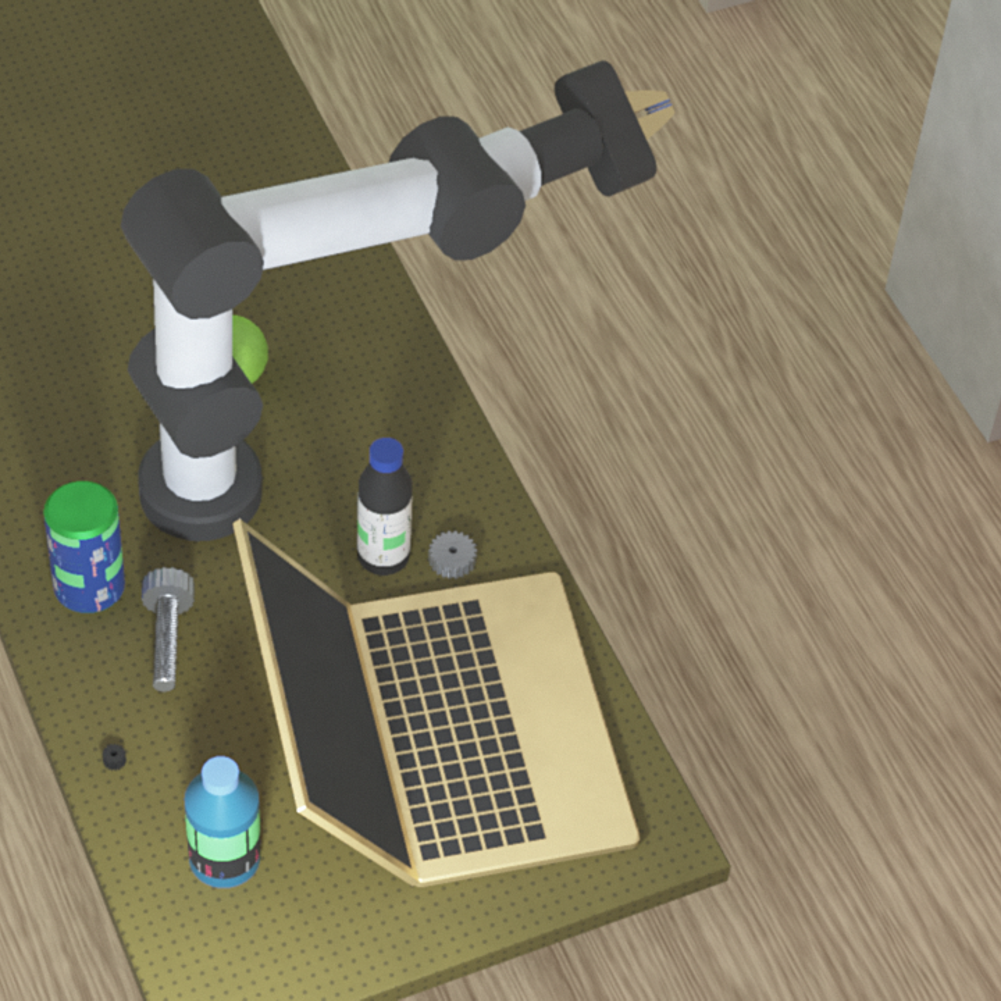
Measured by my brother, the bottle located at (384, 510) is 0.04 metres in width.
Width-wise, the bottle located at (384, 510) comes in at 0.04 metres.
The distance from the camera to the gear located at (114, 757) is 2.17 metres.
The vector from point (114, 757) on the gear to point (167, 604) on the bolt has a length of 0.14 metres.
